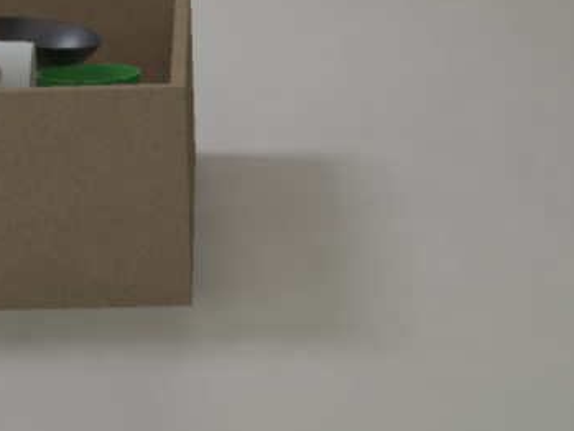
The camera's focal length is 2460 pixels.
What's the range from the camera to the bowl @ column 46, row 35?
210 cm
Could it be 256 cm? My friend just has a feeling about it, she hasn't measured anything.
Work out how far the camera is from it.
210 cm
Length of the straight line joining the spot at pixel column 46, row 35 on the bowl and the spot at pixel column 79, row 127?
31 cm
